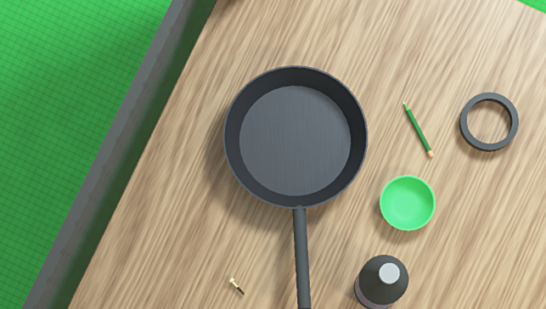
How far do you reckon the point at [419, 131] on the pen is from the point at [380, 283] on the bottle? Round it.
about 0.4 meters
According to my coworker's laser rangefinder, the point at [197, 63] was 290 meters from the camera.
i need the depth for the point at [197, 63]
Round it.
About 3 meters, going by the photo. Is 290 meters a typo?
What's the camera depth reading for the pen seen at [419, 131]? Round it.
about 2.9 meters
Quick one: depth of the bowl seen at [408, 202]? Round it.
about 2.9 meters
